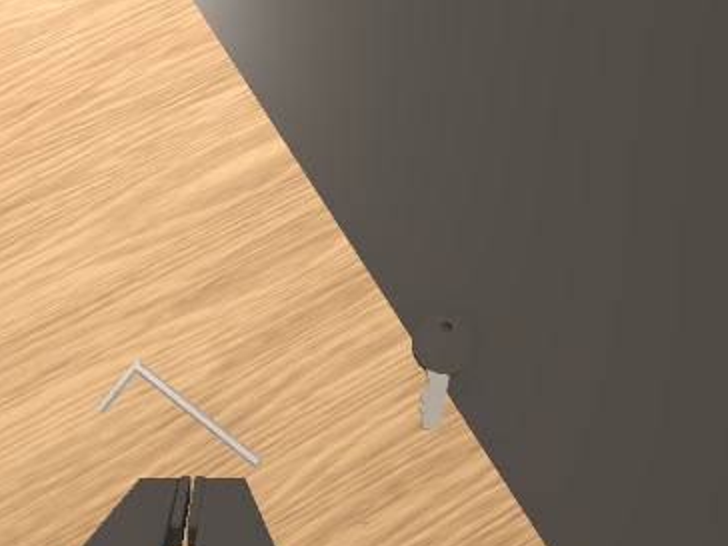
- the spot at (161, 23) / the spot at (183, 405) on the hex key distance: 178mm
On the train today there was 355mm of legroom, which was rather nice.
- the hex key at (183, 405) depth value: 220mm
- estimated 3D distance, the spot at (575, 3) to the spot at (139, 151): 207mm
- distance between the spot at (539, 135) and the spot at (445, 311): 88mm
